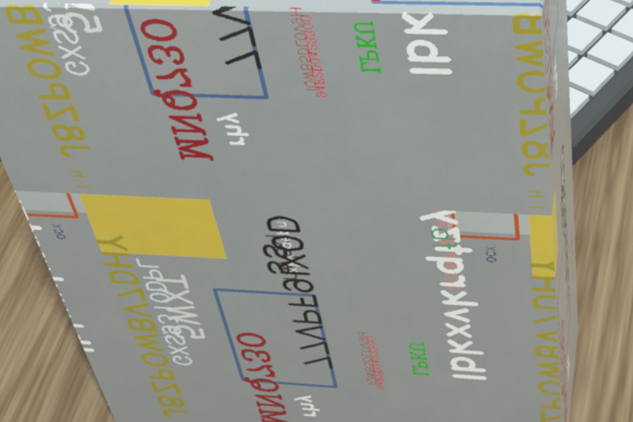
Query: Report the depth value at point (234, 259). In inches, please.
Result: Roughly 18.9 in
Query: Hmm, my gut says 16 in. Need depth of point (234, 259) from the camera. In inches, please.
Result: Roughly 18.9 in
